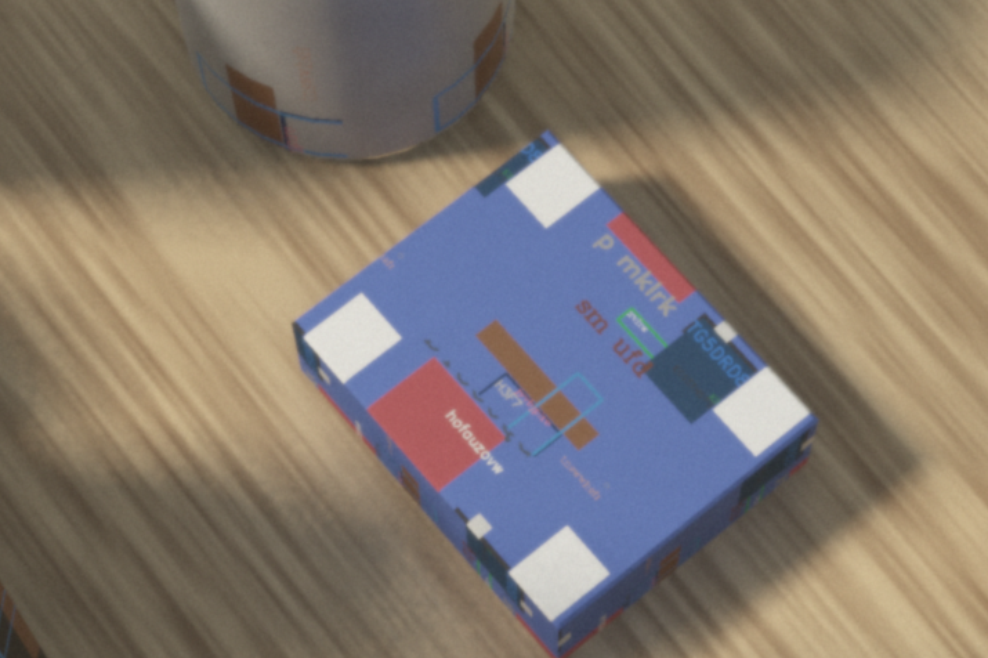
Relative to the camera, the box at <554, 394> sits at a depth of 55.6 cm.
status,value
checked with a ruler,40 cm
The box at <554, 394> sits 40 cm from the camera.
